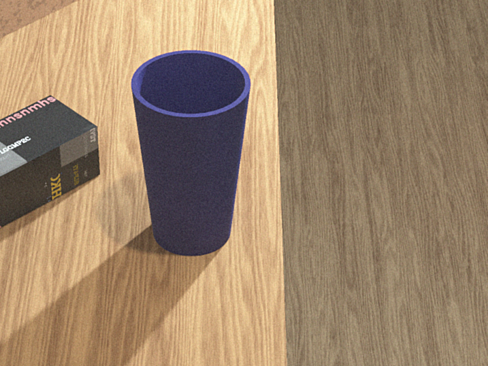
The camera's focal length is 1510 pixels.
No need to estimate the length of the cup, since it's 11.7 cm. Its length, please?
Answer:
11.7 cm
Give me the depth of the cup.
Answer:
80.2 cm
